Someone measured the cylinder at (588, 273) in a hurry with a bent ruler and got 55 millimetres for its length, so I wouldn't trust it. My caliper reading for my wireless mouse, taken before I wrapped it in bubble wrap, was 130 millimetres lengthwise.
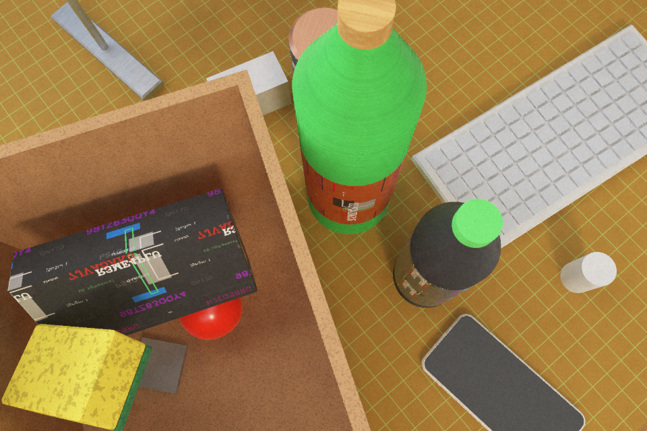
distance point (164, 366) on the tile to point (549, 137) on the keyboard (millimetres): 457
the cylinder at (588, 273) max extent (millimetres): 52
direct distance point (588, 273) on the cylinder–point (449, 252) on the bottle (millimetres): 201
